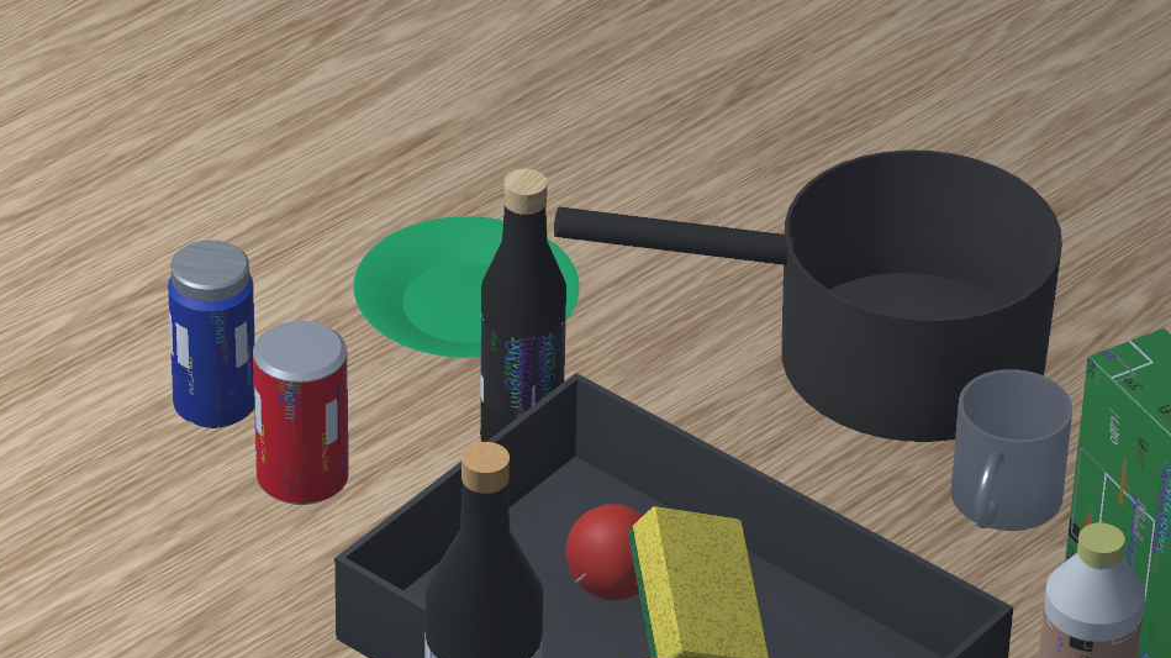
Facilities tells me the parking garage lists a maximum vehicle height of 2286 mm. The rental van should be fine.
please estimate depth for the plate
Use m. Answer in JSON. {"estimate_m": 3.76}
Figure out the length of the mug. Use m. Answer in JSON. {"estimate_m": 0.11}
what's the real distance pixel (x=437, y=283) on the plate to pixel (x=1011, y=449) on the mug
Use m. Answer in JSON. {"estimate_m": 0.49}
